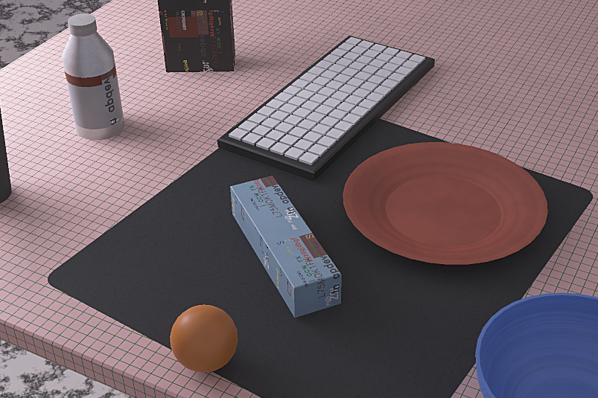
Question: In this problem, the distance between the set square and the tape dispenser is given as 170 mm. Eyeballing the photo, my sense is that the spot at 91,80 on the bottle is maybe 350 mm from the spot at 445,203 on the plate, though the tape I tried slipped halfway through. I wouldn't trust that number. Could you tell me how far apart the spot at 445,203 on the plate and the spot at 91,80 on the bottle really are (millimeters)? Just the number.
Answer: 415

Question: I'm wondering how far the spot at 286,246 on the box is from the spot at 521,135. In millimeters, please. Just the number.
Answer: 367

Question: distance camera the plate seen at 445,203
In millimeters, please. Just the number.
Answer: 959

